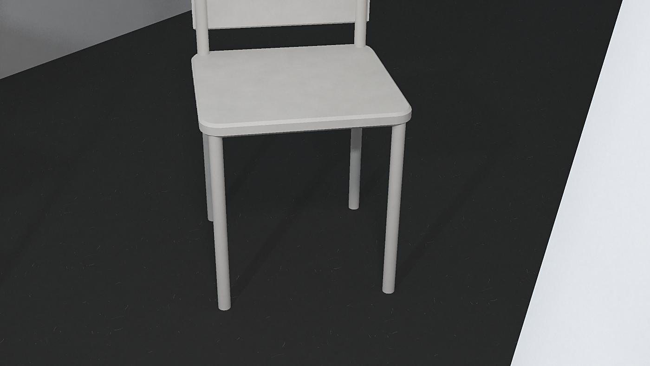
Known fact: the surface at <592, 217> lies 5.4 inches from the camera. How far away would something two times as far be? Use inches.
It works out to 10.8 inches.
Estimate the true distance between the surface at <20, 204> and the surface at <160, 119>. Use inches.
24.2 inches
